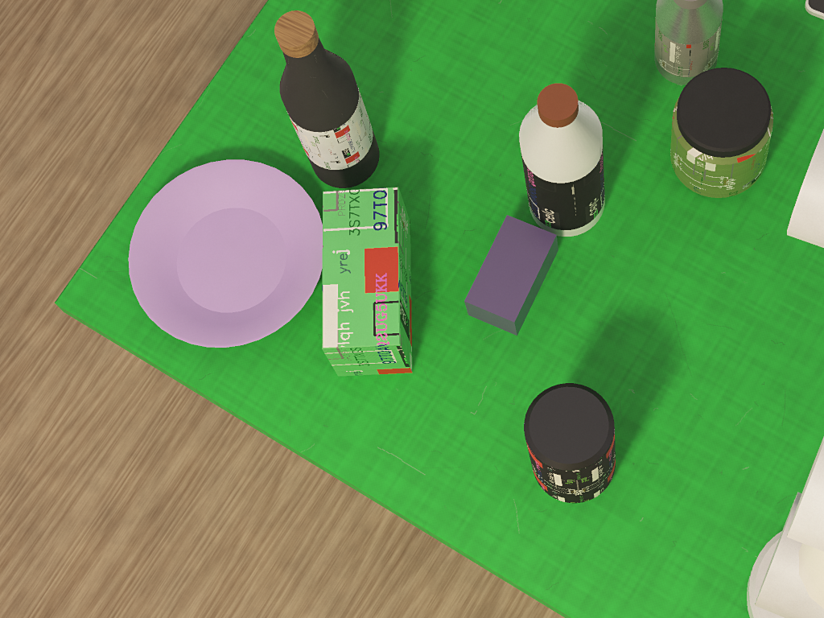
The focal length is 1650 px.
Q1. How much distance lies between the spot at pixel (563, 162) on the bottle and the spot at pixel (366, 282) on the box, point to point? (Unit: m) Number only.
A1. 0.18

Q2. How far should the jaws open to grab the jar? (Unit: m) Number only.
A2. 0.08

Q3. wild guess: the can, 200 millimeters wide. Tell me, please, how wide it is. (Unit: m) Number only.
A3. 0.06

